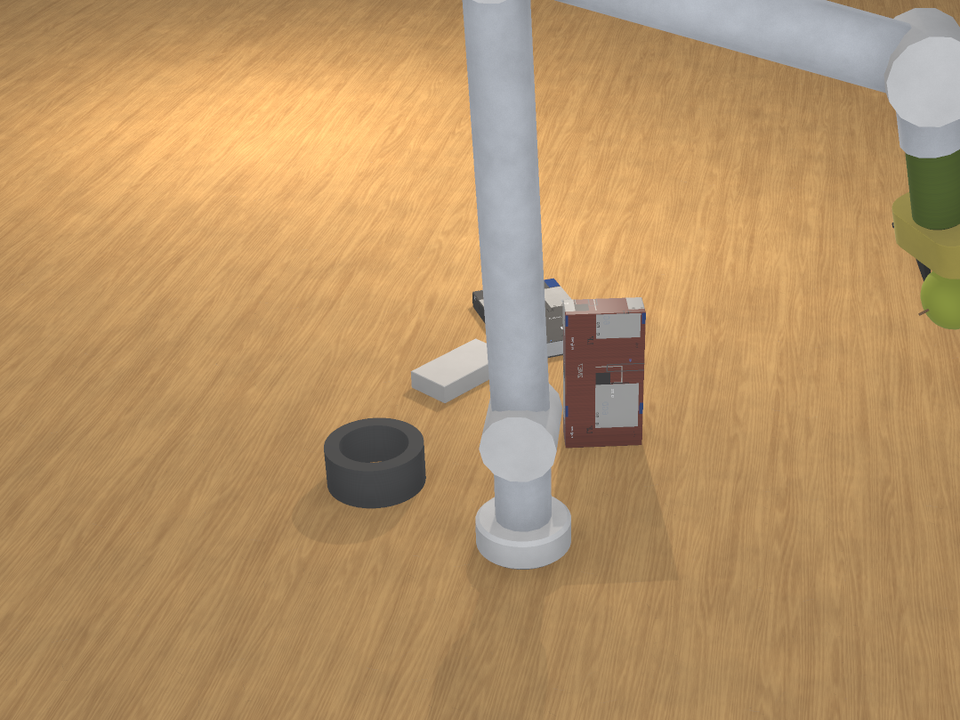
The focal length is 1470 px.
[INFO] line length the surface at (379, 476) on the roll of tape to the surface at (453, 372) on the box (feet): 0.9
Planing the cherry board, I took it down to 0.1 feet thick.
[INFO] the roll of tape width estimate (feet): 0.3
